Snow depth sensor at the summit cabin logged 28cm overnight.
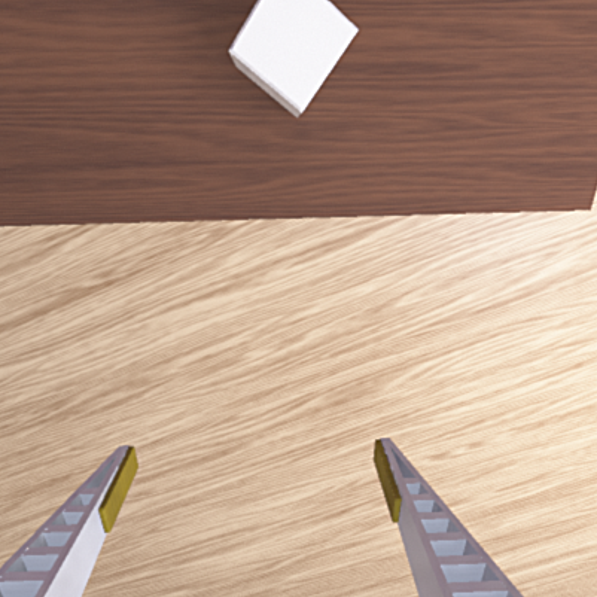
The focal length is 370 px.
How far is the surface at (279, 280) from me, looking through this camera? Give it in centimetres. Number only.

25.4

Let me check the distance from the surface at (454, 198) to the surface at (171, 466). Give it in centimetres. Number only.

29.8

